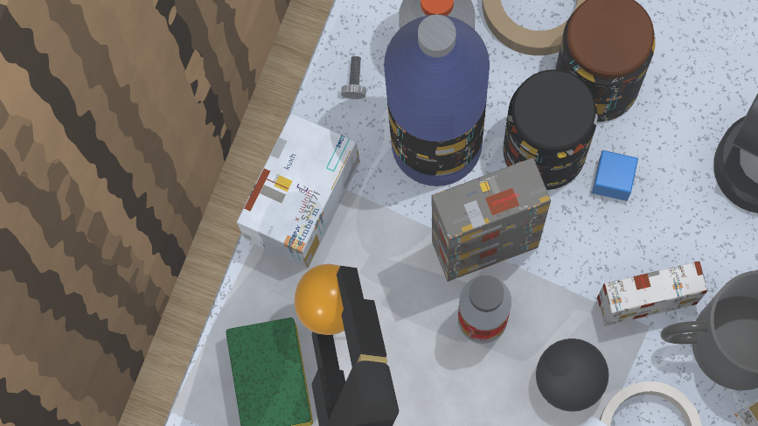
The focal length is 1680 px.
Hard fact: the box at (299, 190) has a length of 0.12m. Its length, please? 0.12m
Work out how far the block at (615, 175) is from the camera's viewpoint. 1.53m
